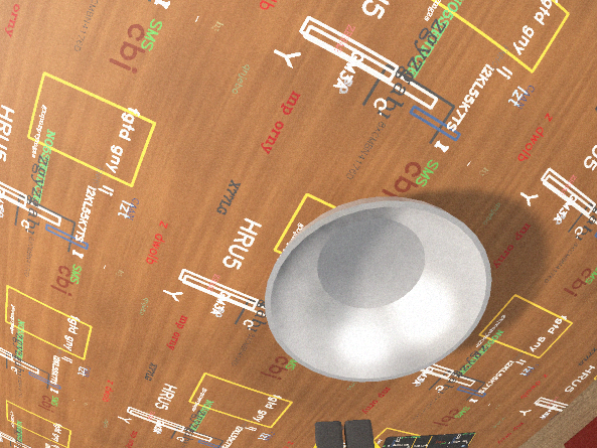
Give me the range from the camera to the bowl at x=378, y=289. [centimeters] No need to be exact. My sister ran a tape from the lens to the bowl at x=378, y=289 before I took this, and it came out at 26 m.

It looks closer to 26 cm, so I'd double-check that 26 m.

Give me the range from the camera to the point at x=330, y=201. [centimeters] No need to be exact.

23 cm

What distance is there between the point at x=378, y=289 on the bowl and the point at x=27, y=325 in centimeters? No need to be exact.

25 cm

